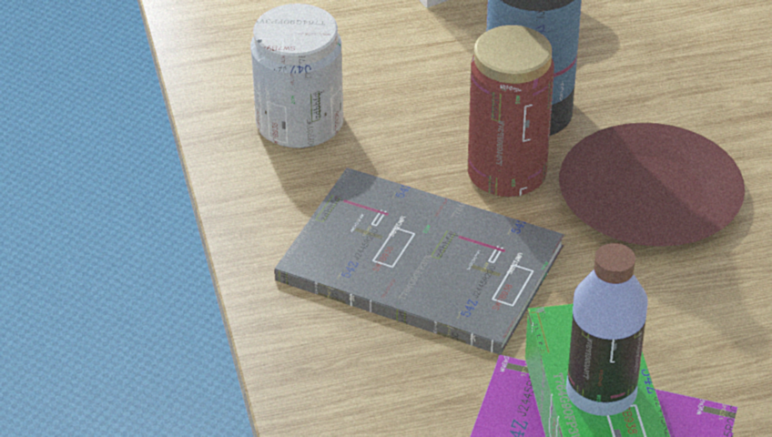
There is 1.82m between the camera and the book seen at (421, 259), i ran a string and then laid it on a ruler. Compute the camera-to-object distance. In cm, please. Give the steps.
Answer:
Depth = 182.0 cm (your figure)
So the depth is 182.0 cm.
